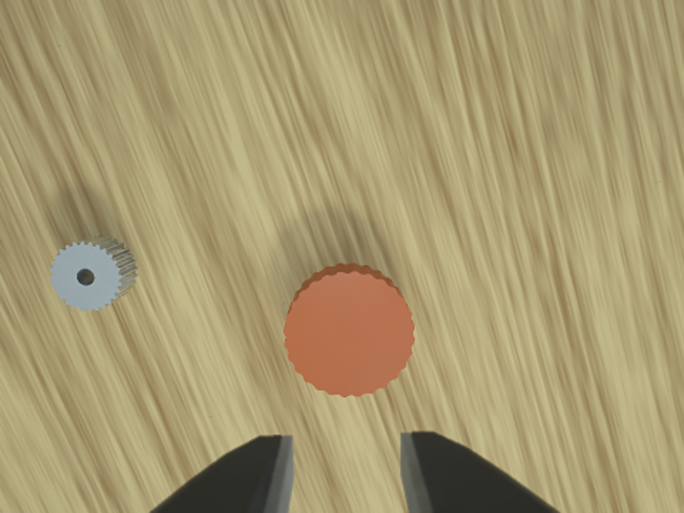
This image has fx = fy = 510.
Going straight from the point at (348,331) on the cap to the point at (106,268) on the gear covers 103 millimeters.
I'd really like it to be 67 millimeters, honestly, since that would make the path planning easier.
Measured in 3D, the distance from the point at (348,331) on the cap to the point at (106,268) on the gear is 103 millimeters.
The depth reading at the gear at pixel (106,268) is 210 millimeters.
